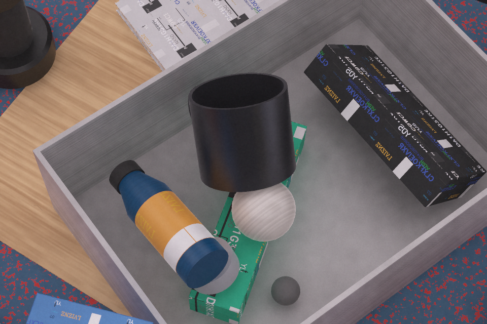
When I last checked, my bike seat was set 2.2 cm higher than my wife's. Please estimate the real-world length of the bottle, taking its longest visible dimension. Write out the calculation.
Depth ≈ 87.4 cm
Endpoints: (117, 166), (214, 277)
Size in the image = √((214 − 117)² + (277 − 166)²) = 147 px
Focal length ≈ 1010 px
Real size = depth × size in the image ÷ focal length = 87.4 × 147 ÷ 1010 = 12.7 cm
